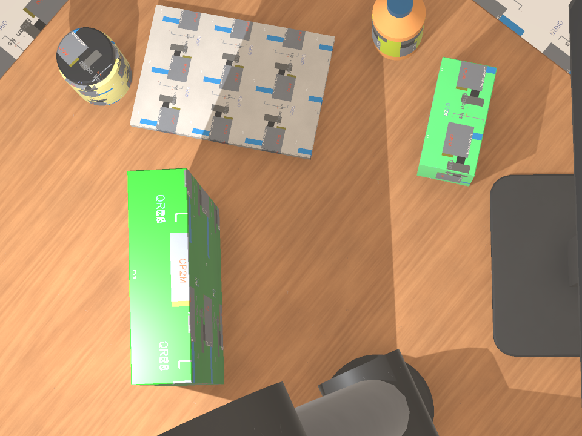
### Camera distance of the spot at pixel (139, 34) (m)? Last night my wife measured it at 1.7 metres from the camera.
1.7 metres

